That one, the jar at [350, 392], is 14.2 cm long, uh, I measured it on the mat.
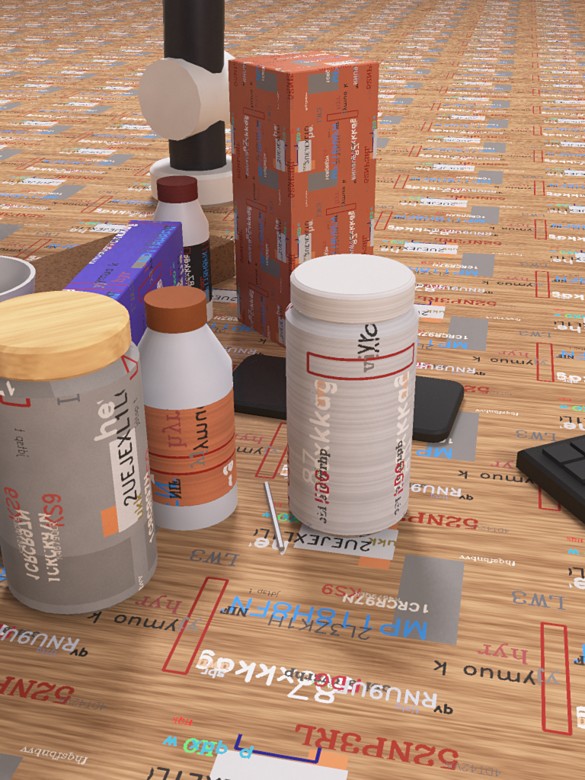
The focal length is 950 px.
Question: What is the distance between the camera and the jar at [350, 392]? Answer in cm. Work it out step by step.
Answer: Physical size ≈ 14.2 cm (as stated)
Endpoints: (352, 254), (352, 537)
Apparent size = 537 - 254 = 283 px
Distance = focal length × physical size / apparent size = 950 × 14.2 / 283 = 47.7 cm
